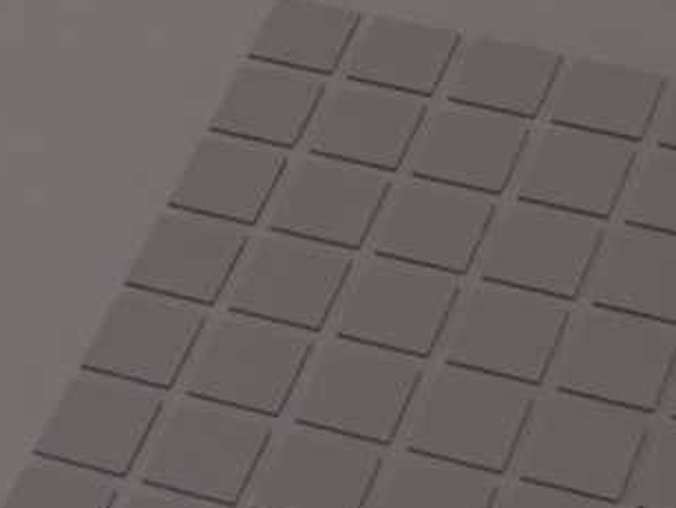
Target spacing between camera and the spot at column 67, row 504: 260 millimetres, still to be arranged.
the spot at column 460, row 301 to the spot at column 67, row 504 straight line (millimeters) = 75
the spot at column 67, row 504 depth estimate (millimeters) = 485
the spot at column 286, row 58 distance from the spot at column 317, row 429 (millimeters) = 85
